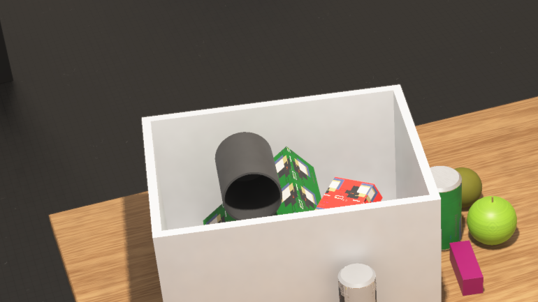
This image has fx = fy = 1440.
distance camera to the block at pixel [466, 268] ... 2.17 meters
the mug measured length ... 0.13 meters
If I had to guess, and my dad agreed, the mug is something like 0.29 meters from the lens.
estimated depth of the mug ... 2.12 meters
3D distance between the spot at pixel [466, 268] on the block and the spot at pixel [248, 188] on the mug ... 0.35 meters
